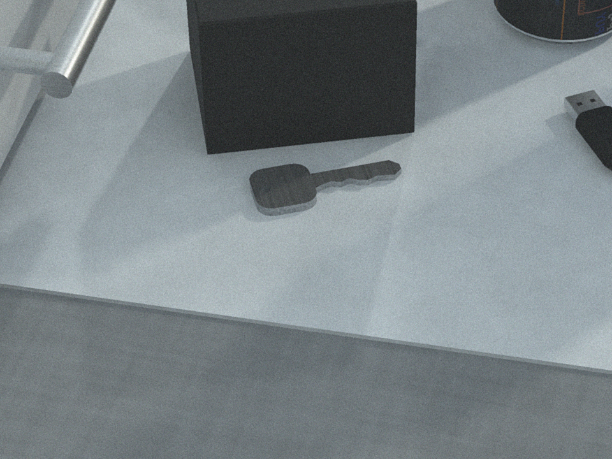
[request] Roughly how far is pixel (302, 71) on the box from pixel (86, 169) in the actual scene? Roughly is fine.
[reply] 0.09 m
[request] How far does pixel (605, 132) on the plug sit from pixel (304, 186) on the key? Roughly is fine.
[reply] 0.11 m
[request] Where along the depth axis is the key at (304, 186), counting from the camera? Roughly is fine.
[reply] 0.7 m
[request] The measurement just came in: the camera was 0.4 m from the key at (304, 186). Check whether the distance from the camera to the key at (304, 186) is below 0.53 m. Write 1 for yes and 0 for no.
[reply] 1
